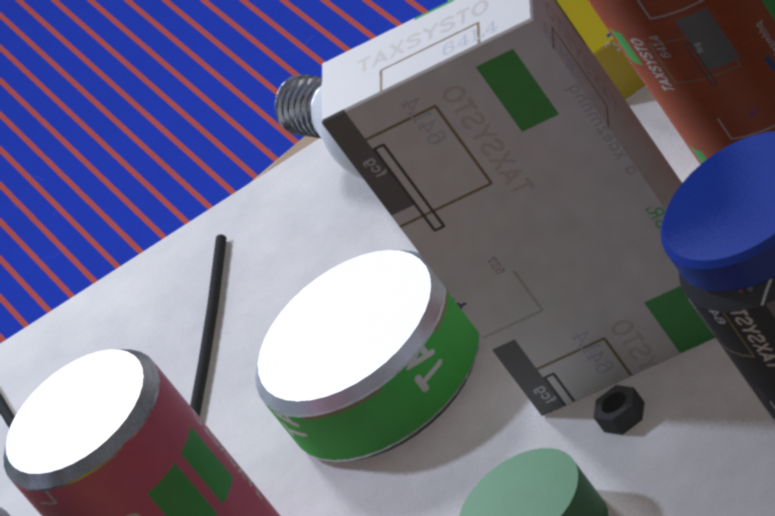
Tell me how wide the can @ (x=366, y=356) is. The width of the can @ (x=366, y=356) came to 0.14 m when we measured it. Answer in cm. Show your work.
Physical span = 14.0 cm (as stated)
So the width is 14.0 cm.
